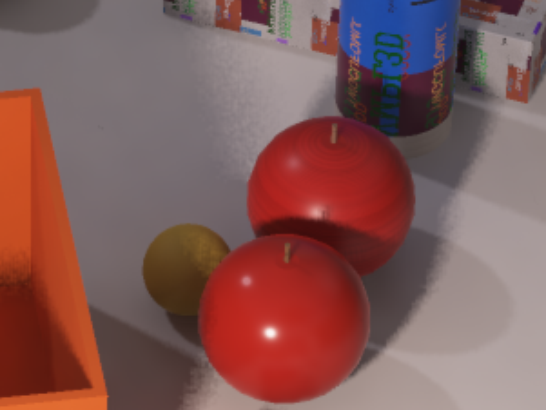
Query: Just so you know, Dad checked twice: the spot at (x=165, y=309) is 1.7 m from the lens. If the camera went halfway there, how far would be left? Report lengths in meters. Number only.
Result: 0.85
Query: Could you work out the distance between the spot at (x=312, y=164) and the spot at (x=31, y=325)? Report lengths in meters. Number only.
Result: 0.11
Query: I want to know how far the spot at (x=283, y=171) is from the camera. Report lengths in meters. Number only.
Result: 1.69
